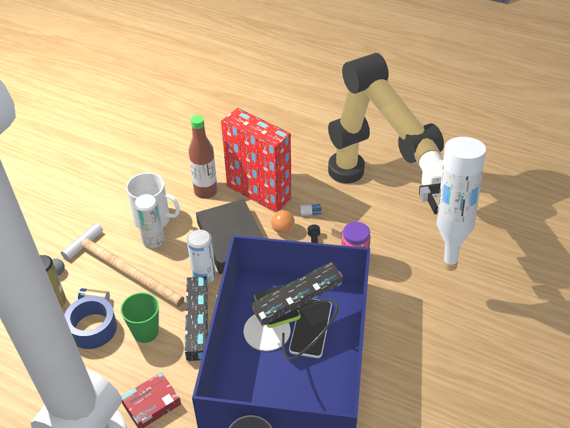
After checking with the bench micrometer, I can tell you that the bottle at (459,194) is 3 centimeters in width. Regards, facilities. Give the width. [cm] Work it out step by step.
True span ~ 3.0 cm, as given
No estimate is needed, so the answer is 3.0 cm.
